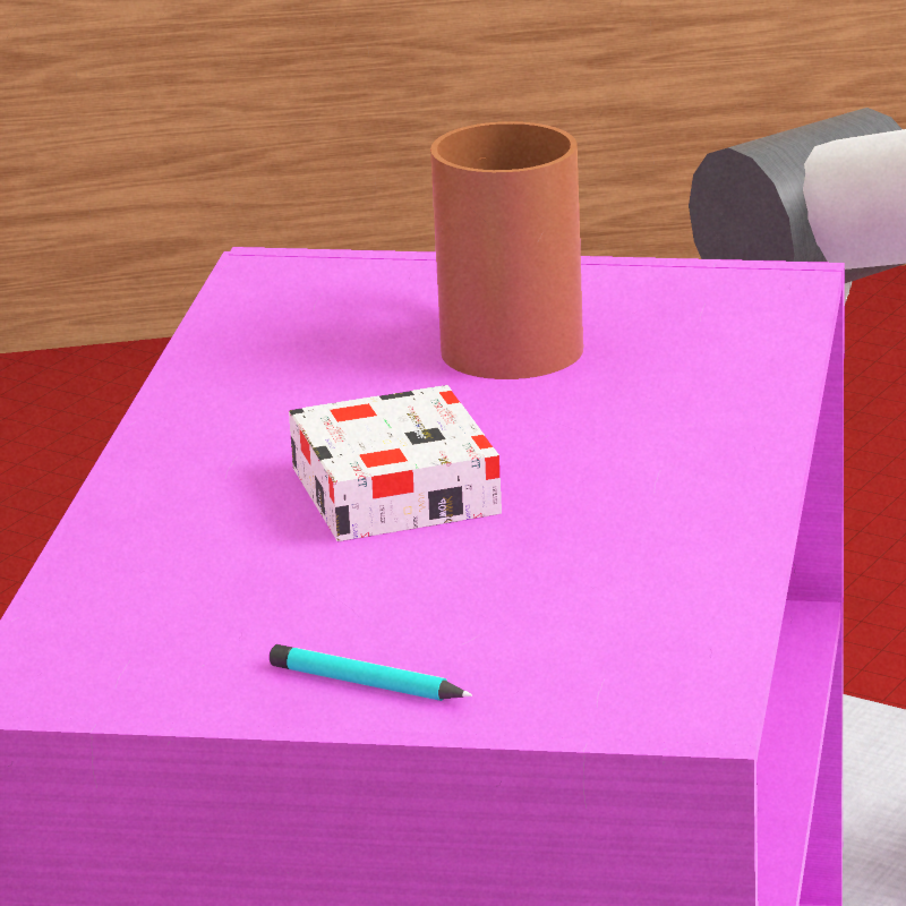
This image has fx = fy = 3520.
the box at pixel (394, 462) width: 0.1 m
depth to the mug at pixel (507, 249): 1.6 m
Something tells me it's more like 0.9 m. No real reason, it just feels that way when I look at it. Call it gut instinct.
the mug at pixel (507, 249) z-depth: 1.6 m
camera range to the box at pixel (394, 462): 1.5 m
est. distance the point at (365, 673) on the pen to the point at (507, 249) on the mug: 0.3 m
